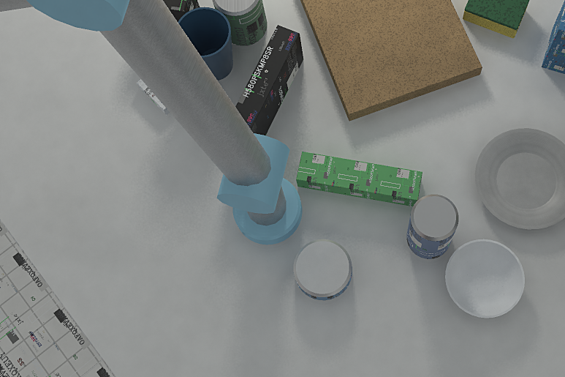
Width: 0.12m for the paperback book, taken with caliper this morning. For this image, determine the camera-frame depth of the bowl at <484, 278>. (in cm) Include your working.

Real size ≈ 11.4 cm
Opposite edges: (445, 278), (524, 278)
Size in pixels = 524 - 445 = 79 px
Focal length ≈ 860 px
Depth = focal length * real size / size in pixels = 860 * 11.4 / 79 = 124.1 cm
